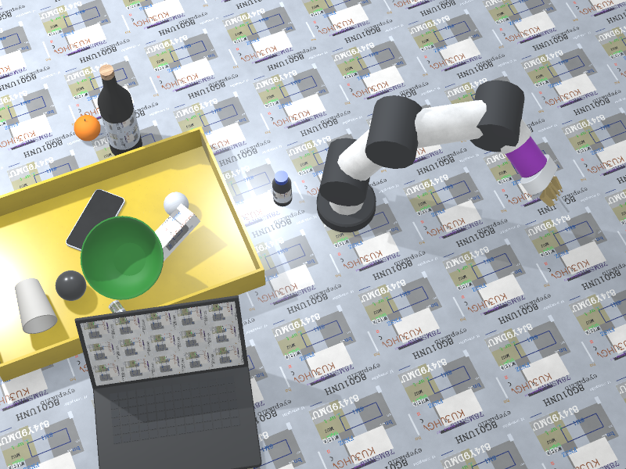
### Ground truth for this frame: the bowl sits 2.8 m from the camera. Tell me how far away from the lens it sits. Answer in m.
From what you told me, 2.8 m.

